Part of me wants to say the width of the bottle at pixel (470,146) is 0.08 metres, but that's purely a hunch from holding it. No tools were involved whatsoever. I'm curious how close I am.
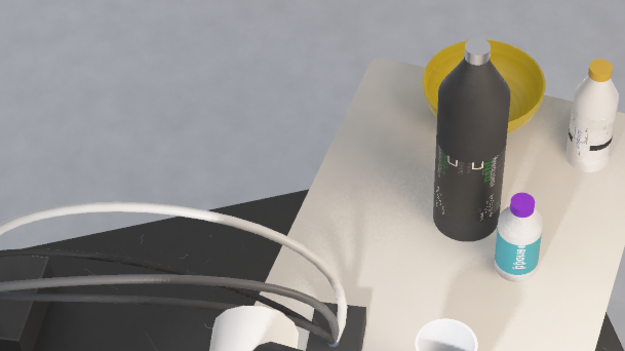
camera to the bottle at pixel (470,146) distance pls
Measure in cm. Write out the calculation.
Physical size ≈ 8.6 cm
Opposite edges: (437, 138), (506, 141)
Size in pixels = √((506 - 437)² + (141 - 138)²) = 69 px
Focal length ≈ 1520 px
Depth = focal length × physical size / size in pixels = 1520 × 8.6 / 69 = 189.4 cm
